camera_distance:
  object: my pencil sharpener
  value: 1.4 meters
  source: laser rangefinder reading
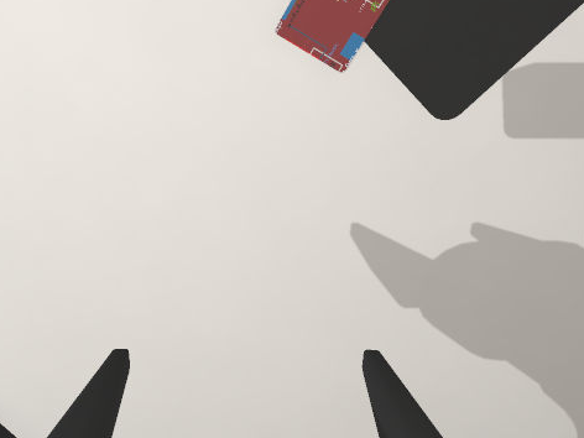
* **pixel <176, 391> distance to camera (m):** 0.458
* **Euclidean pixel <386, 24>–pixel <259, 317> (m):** 0.237
